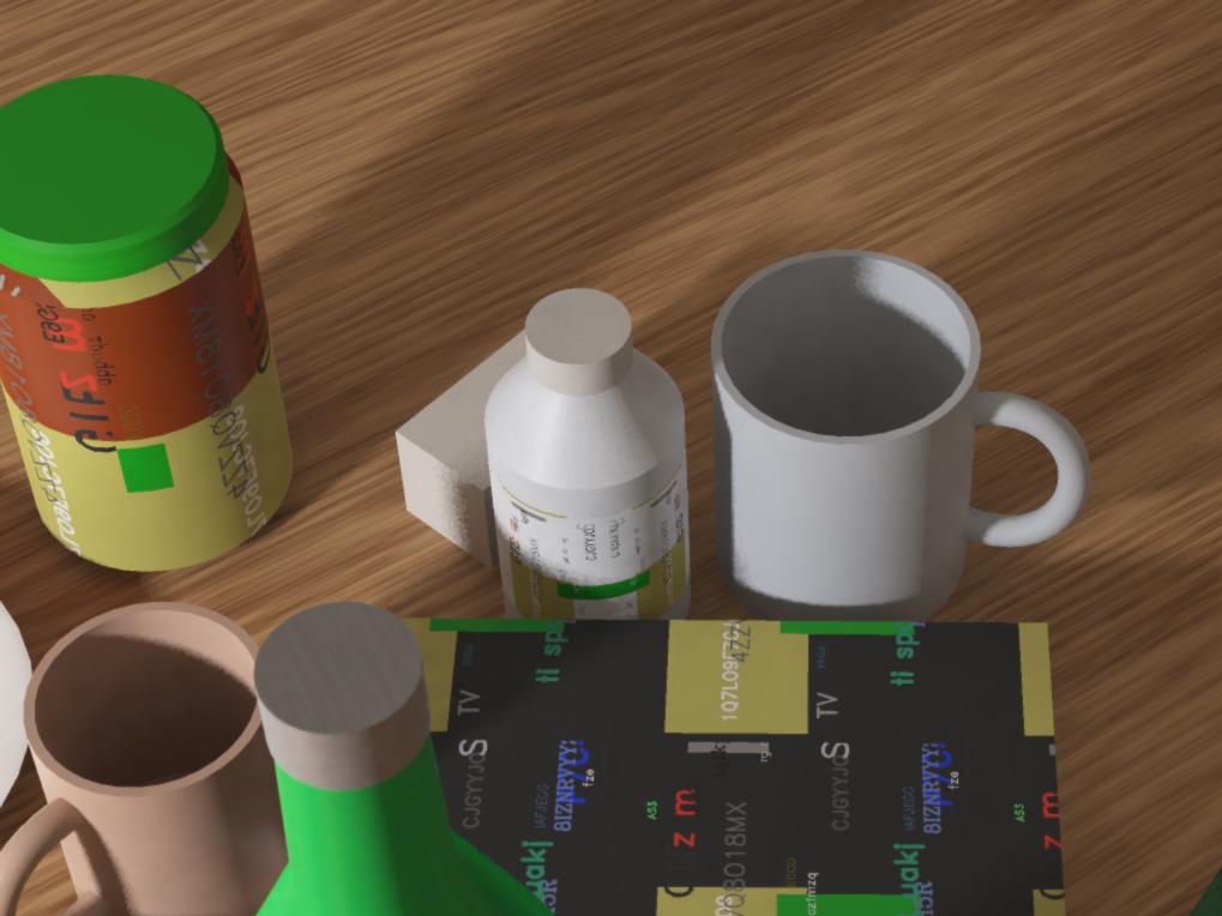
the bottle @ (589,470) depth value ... 846 millimetres
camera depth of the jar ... 848 millimetres
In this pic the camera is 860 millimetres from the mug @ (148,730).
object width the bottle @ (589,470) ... 57 millimetres
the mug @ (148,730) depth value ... 860 millimetres
